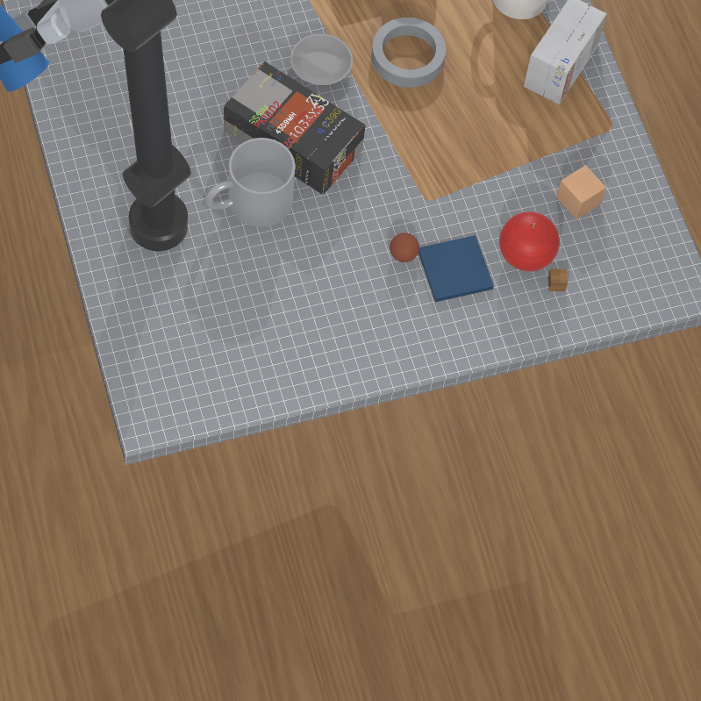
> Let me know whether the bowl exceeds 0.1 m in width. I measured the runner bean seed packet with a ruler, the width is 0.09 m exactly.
nope
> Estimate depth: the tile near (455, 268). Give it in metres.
about 2.9 m
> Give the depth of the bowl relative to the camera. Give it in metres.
about 3.07 m
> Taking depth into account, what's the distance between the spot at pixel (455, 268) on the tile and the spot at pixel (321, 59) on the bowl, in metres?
about 0.38 m
